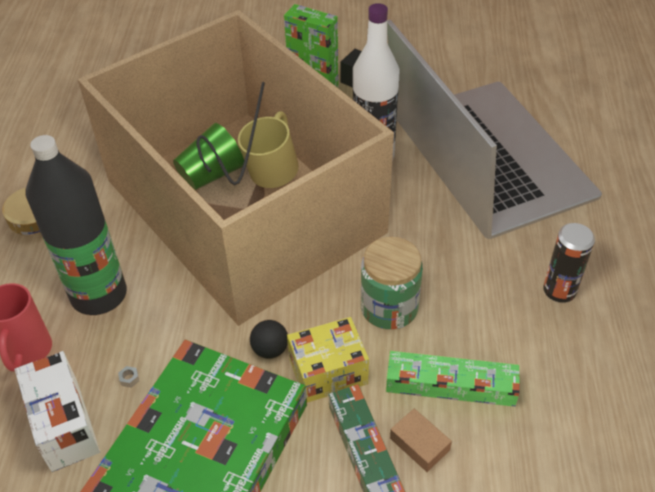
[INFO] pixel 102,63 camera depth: 1.699 m.
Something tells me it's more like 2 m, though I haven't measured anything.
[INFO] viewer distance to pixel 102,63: 1.699 m.
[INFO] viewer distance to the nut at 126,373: 1.212 m.
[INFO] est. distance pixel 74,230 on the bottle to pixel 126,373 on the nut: 0.22 m.
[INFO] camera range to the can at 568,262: 1.21 m.
